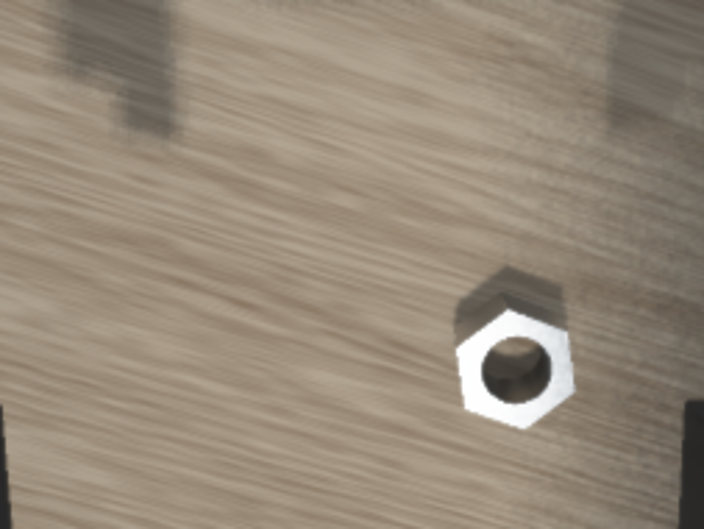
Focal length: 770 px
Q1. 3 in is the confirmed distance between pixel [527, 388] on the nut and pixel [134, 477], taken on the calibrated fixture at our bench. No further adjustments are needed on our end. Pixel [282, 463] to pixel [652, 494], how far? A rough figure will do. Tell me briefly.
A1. From pixel [282, 463] to pixel [652, 494] it is 3 in.

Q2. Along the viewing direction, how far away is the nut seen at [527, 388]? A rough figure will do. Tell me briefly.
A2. The distance between the lens and the nut seen at [527, 388] is 6 in.

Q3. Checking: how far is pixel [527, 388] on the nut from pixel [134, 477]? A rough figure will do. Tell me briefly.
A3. As the crow flies, pixel [527, 388] on the nut to pixel [134, 477] is 3 in.

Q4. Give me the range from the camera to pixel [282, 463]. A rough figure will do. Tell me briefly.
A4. Relative to the camera, pixel [282, 463] sits at a depth of 6 in.

